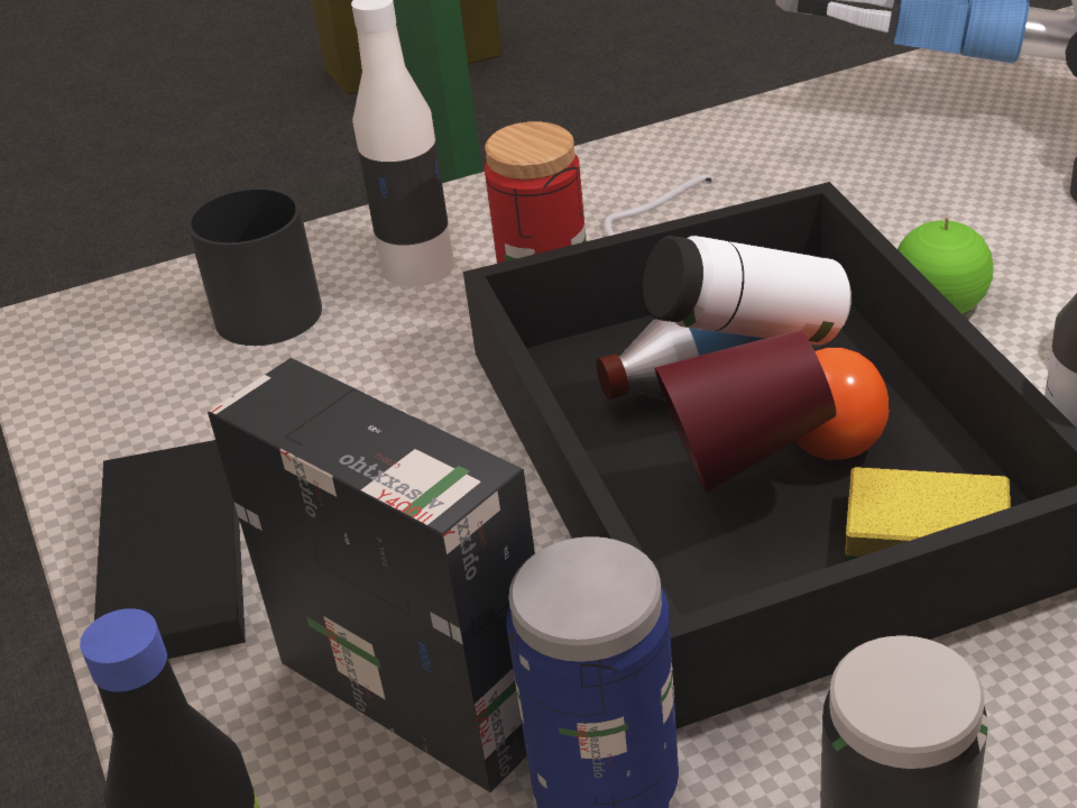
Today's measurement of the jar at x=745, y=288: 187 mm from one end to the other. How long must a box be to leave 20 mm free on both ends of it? 227 mm
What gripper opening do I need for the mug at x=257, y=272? approx. 107 mm
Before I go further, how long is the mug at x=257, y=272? approx. 165 mm
